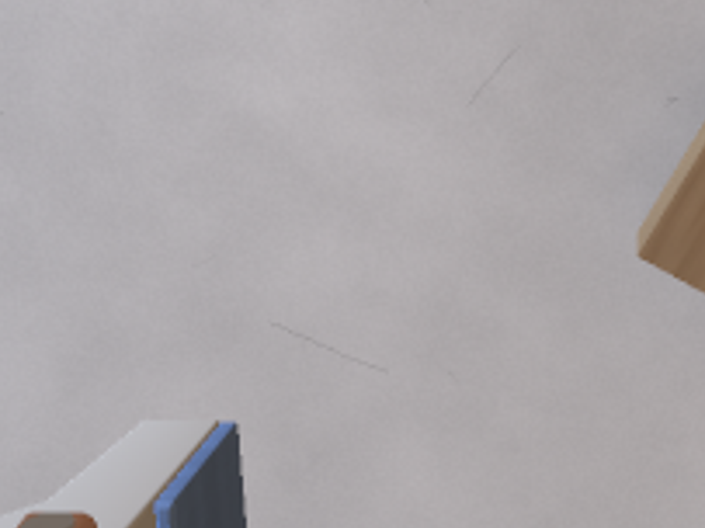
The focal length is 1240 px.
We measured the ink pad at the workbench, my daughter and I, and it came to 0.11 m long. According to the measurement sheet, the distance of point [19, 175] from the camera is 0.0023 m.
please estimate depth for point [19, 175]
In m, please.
I think there's been a mix-up: it looks like 0.239 m, not 0.0023 m.
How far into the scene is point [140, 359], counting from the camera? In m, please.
0.246 m
